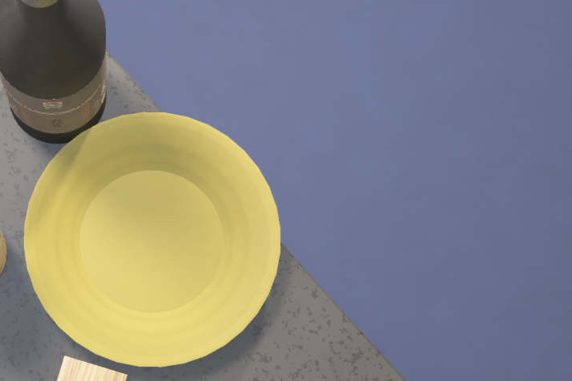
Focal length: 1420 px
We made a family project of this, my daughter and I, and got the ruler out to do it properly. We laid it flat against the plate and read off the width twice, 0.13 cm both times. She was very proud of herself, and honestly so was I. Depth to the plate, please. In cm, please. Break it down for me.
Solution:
0.13 cm can't be right, so I'll go by the picture.
True span ≈ 19.2 cm
Opposite edges: (24, 239), (280, 239)
Apparent span = 280 − 24 = 256 px
Depth = focal length × true span ÷ apparent span = 1420 × 19.2 ÷ 256 = 106.5 cm
